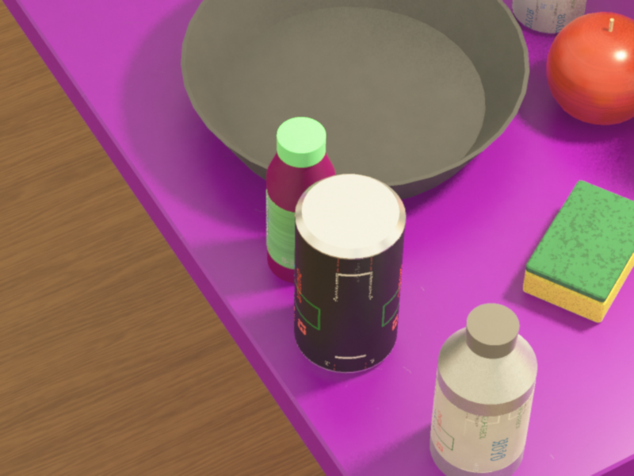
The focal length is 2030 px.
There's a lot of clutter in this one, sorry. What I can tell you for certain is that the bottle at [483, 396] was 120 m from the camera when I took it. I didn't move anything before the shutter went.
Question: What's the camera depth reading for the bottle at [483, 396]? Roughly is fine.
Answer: It looks closer to 116 cm, so I'd double-check that 120 m.

